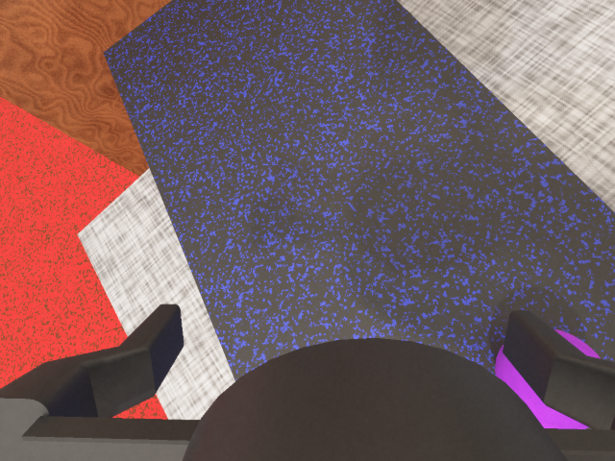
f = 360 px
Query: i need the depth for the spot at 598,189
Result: 7.7 inches.
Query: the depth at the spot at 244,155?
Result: 10.7 inches.
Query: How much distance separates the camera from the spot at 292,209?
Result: 9.7 inches.
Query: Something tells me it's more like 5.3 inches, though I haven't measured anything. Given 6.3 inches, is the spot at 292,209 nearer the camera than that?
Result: No.
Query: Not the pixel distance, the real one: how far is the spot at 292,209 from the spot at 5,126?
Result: 71.9 inches.
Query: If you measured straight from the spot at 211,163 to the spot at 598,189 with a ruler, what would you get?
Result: 9.8 inches.
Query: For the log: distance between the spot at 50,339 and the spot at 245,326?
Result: 47.4 inches.
